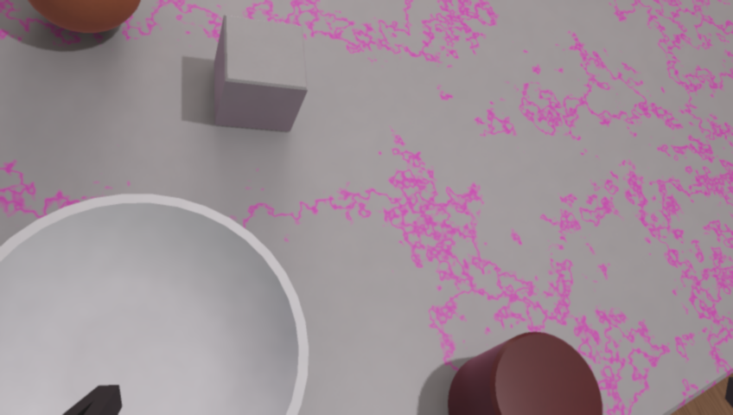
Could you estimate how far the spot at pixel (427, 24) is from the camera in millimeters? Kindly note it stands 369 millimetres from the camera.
369 millimetres
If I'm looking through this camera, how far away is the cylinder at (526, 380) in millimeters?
Approx. 245 millimetres
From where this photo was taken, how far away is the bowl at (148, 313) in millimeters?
Approx. 243 millimetres
